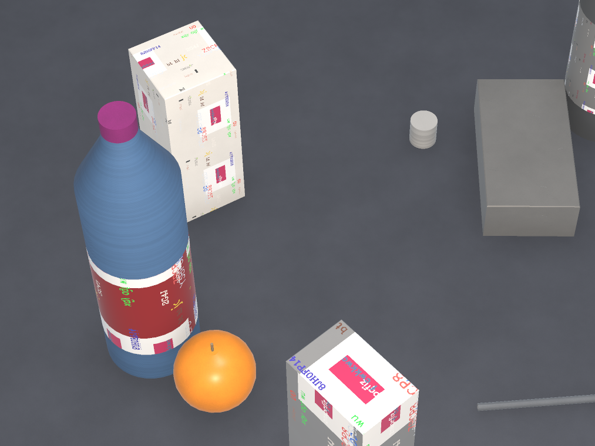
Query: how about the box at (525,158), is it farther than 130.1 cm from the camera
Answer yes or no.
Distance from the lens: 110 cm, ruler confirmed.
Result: No
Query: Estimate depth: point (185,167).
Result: 106.6 cm
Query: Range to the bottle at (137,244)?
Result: 90.8 cm
